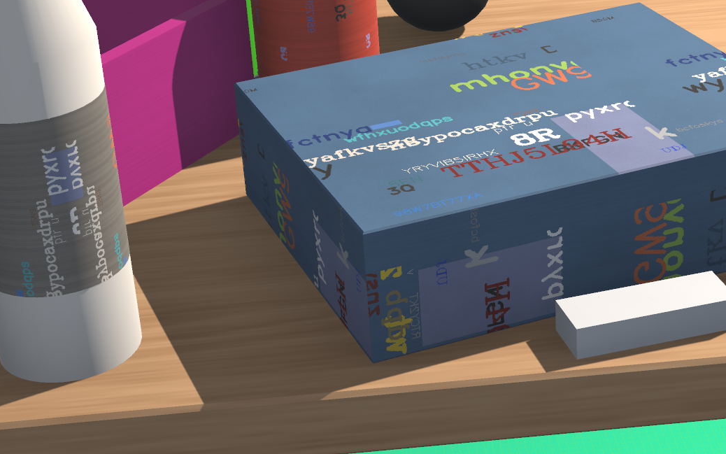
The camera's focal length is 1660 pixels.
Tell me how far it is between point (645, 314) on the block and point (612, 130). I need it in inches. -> 3.6
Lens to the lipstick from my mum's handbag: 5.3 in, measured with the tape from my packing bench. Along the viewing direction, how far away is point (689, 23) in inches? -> 39
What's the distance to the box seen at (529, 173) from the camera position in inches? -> 26.9
